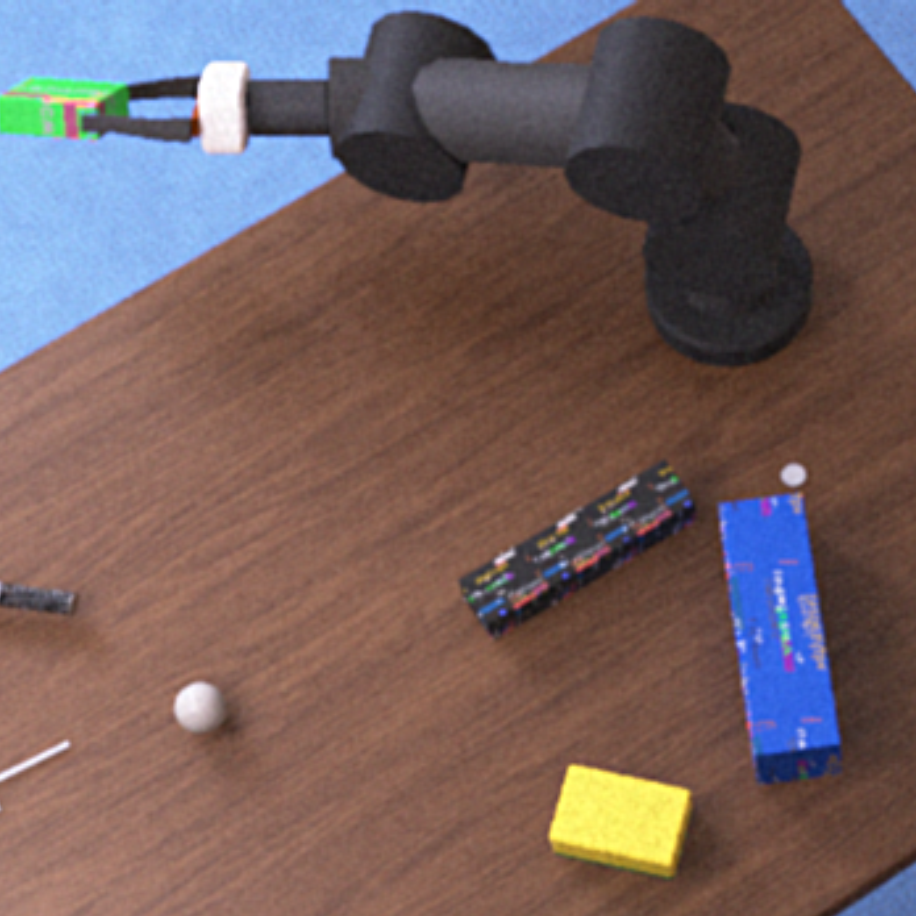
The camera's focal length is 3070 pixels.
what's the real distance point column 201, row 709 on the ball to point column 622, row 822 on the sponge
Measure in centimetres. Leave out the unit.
35
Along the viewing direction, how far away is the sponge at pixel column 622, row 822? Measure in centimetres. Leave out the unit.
236
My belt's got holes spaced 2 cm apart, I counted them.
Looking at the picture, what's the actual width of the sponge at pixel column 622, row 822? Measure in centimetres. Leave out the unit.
7
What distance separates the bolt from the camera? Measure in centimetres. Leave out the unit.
245
